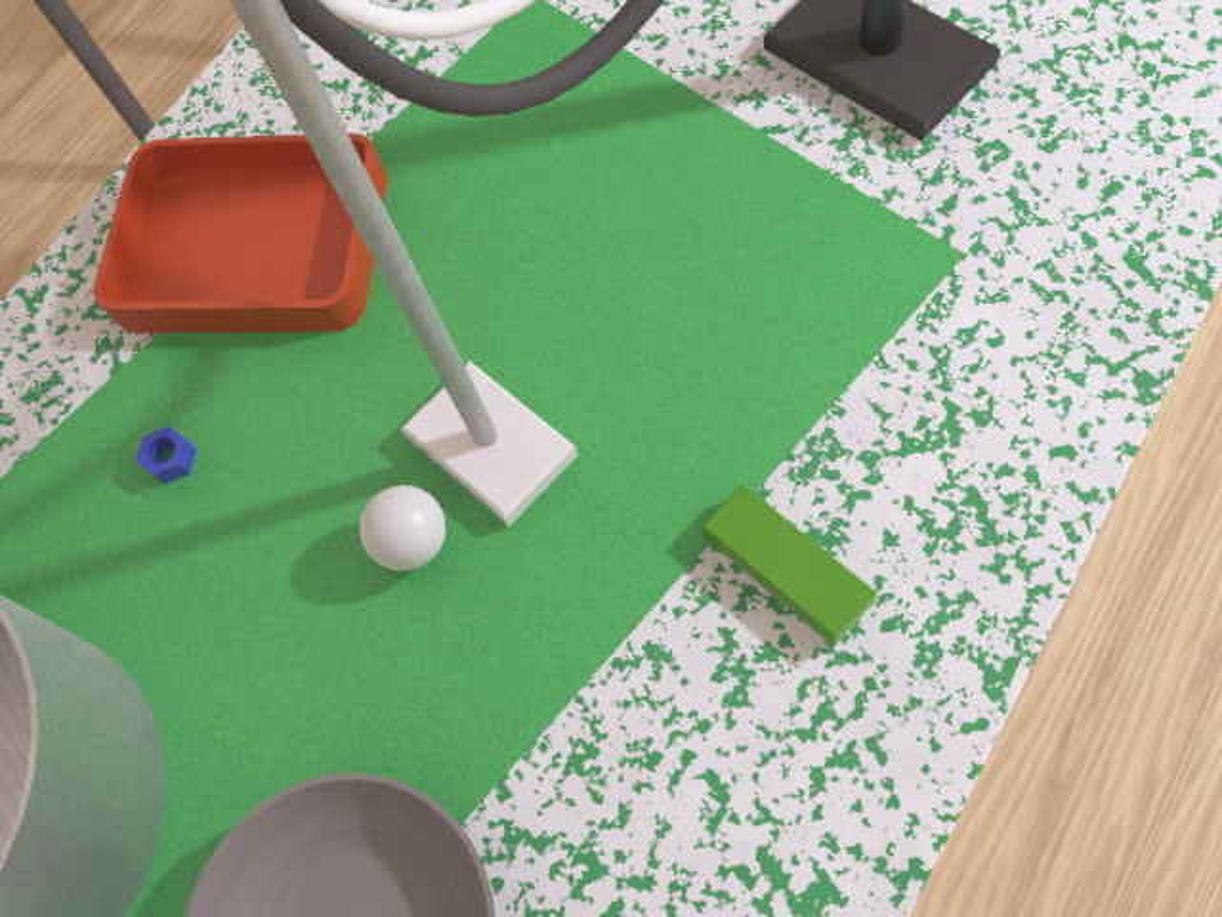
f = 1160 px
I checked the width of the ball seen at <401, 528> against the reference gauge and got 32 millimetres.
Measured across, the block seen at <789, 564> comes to 26 millimetres.
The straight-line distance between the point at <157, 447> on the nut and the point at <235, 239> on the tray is 109 millimetres.
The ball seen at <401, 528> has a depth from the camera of 441 millimetres.
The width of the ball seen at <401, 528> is 32 millimetres.
